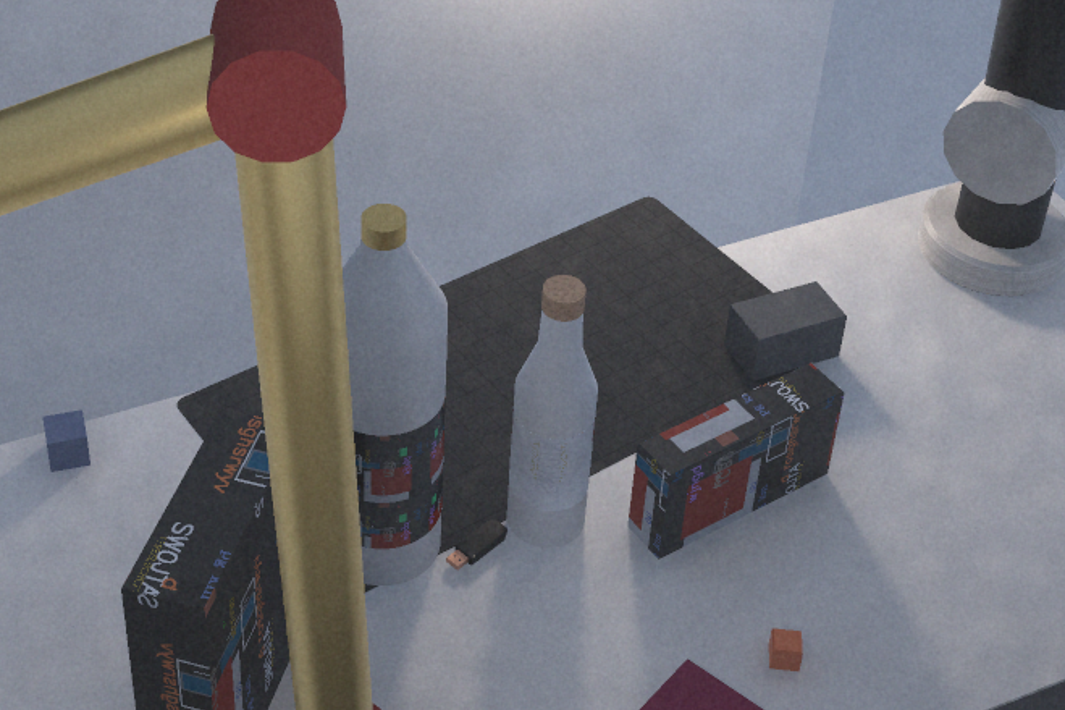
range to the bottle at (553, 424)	130 cm.
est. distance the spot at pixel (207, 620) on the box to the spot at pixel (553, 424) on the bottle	32 cm.
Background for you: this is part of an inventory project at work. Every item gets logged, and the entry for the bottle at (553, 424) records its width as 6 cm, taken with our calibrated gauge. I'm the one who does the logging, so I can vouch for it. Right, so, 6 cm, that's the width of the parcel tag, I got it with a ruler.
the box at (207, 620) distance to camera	112 cm.
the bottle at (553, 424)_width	6 cm.
